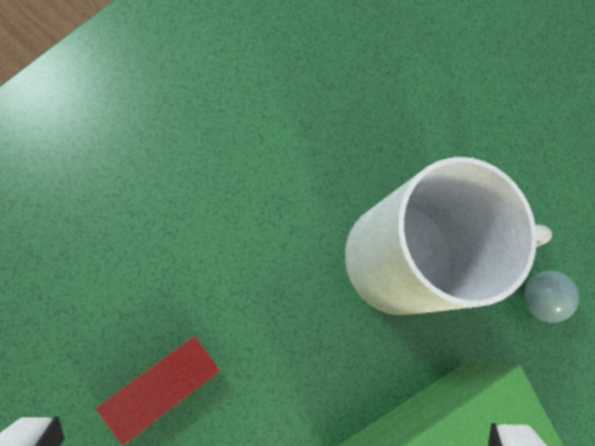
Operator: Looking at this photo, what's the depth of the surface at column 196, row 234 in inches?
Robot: 15.4 inches or so.
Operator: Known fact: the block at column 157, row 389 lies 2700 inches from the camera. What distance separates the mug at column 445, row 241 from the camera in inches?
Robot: Roughly 16.5 inches from the viewpoint.
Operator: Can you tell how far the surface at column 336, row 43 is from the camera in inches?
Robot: Maybe 17.4 inches.
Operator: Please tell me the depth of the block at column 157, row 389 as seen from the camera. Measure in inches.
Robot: I think there's been a mix-up: it looks like 13.7 inches, not 2700 inches.
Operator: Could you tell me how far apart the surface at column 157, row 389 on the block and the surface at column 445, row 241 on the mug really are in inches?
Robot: Roughly 9.1 inches in a straight line.
